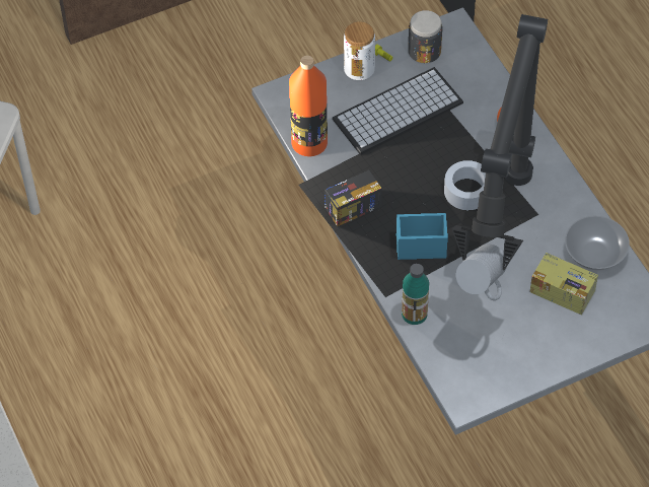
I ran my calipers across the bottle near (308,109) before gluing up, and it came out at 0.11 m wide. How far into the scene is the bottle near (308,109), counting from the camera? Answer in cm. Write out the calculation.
Actual span = 11.0 cm (from the question)
Endpoints: (290, 106), (325, 105)
Span in the image = sqrt((325 - 290)**2 + (106 - 105)**2) = 35 px
Focal length ~ 1960 px
Depth = focal length * actual span / span in the image = 1960 * 11.0 / 35 = 616.0 cm
